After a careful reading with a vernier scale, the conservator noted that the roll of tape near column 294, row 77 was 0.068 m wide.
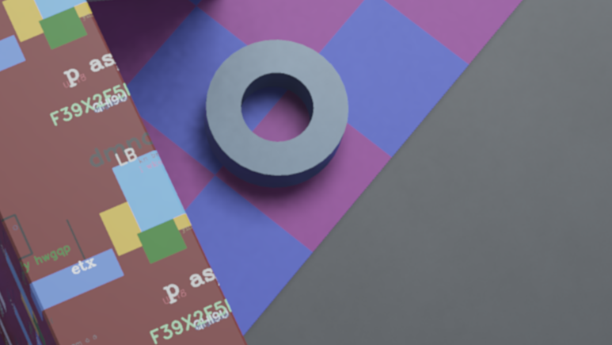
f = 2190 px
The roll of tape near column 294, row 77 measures 0.068 m across.
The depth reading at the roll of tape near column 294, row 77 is 1.065 m.
